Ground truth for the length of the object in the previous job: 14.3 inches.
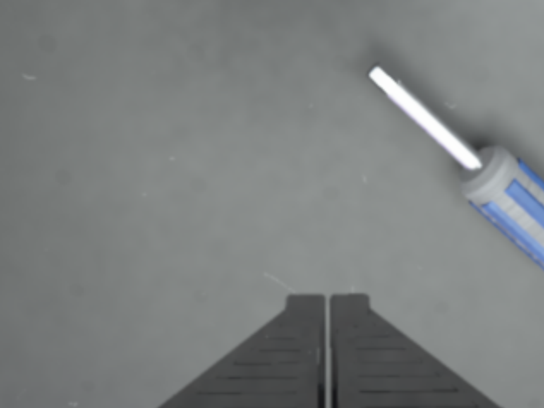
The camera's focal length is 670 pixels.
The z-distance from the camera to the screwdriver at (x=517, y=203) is 9.4 inches.
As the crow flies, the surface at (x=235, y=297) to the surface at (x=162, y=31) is 4.6 inches.
